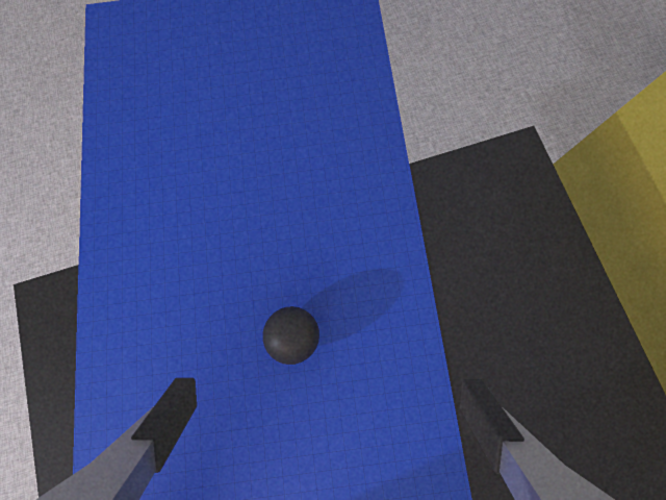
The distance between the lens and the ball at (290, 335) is 0.35 m.
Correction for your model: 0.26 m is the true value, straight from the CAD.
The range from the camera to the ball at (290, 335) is 0.26 m.
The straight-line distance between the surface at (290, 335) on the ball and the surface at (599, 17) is 1.25 m.
